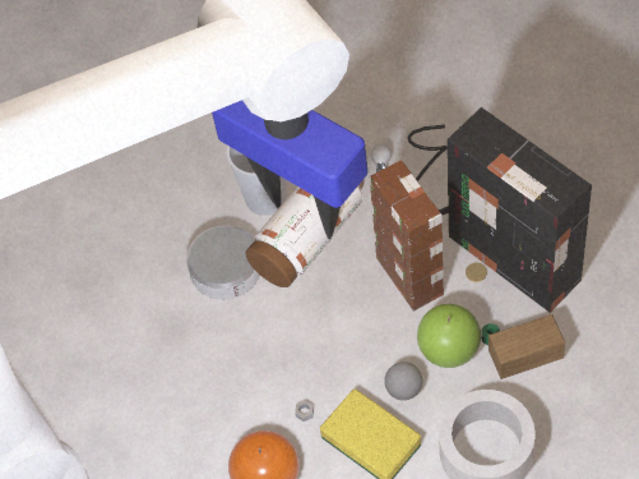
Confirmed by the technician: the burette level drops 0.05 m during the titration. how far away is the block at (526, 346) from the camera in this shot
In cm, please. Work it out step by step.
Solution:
Actual size ≈ 8.3 cm
Opposite edges: (491, 358), (561, 335)
Apparent size = sqrt((561 - 491)^2 + (358 - 335)^2) = 74 px
Focal length ≈ 1740 px
Distance = focal length * actual size / apparent size = 1740 * 8.3 / 74 = 195.2 cm
